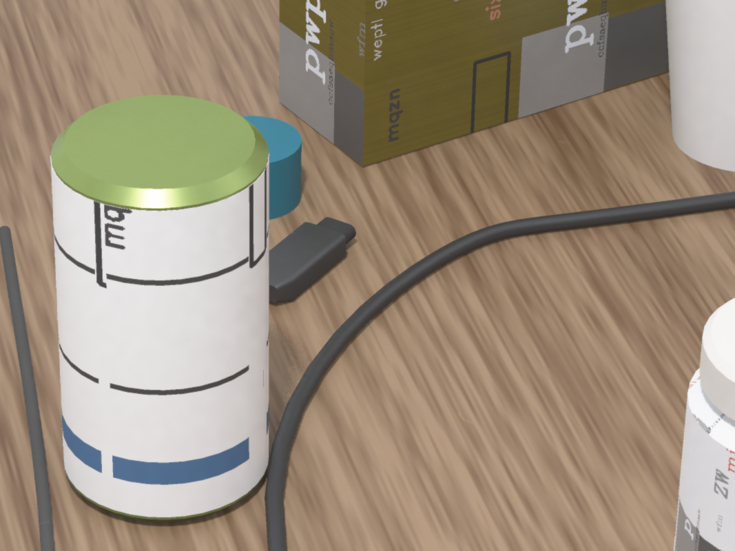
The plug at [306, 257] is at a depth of 1068 millimetres.
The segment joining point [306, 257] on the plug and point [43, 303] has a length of 94 millimetres.
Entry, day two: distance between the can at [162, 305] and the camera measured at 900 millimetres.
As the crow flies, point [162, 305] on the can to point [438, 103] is 271 millimetres.
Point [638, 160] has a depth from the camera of 1148 millimetres.
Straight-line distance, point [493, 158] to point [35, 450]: 254 millimetres.
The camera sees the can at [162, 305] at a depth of 900 millimetres.
